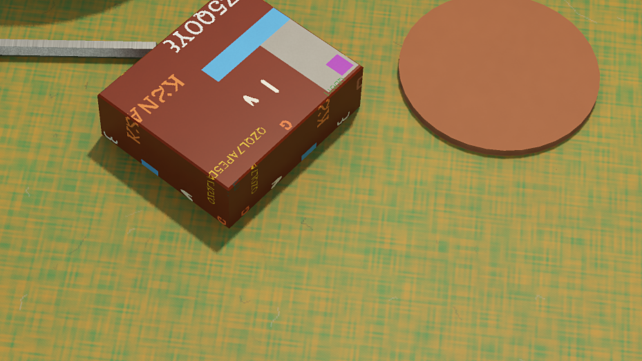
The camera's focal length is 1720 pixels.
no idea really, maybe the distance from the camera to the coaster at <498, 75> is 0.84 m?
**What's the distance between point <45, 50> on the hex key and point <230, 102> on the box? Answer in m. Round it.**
Looks like 0.1 m.

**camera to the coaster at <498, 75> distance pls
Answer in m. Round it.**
I'd say 0.77 m.

